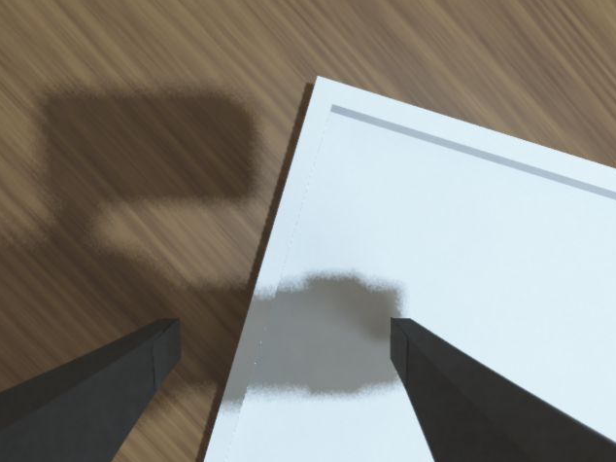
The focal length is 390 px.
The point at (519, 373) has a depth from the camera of 16 cm.
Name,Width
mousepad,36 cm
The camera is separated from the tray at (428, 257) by 15 cm.
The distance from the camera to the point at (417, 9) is 15 cm.
